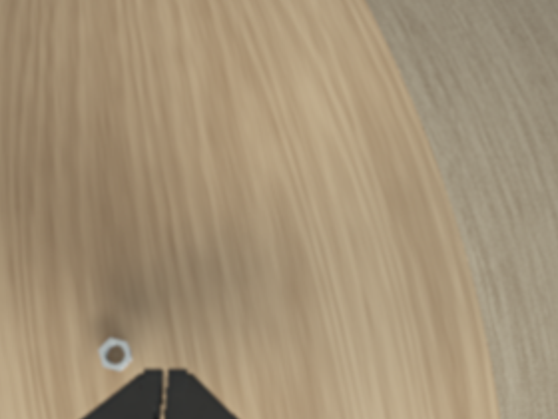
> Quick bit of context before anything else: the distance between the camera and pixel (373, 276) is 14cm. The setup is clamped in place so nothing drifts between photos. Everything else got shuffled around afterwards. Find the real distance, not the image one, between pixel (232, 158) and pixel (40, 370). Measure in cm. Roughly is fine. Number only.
9
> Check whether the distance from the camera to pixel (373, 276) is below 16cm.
yep
